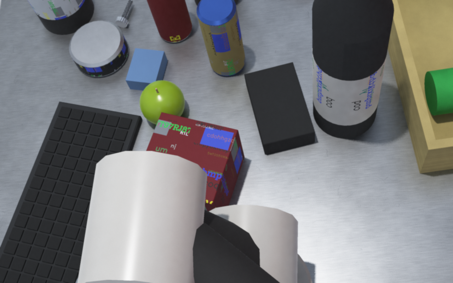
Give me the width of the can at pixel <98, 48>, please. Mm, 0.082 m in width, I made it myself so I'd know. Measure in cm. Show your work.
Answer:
True span = 8.2 cm (as stated)
There's nothing to calculate: the width is 8.2 cm.
